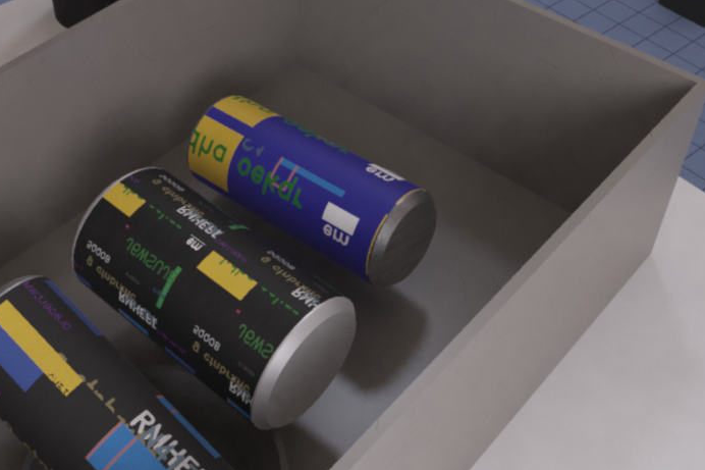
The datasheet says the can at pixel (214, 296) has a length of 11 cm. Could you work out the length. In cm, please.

The span of the can at pixel (214, 296) along its longest direction is 11 cm.

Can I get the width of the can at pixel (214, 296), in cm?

The can at pixel (214, 296) measures 5.3 cm across.

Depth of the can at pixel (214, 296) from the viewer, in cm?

Measured from the camera, the can at pixel (214, 296) is 34.9 cm away.

